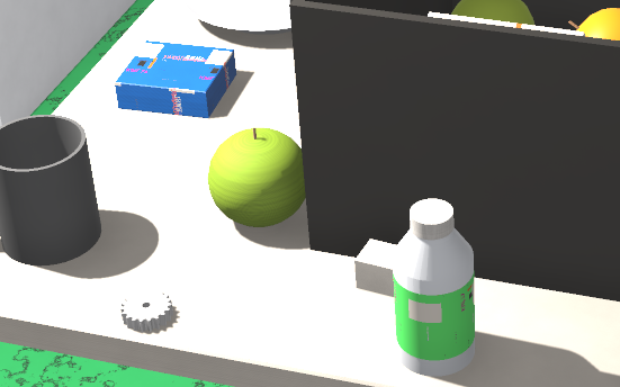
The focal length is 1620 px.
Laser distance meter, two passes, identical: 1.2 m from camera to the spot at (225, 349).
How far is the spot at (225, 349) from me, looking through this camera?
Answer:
1.2 m.
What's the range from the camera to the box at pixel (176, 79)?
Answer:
Approx. 1.458 m.
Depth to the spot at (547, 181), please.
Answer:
Approx. 1.169 m.
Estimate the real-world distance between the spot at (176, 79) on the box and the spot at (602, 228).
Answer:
Approx. 0.455 m.
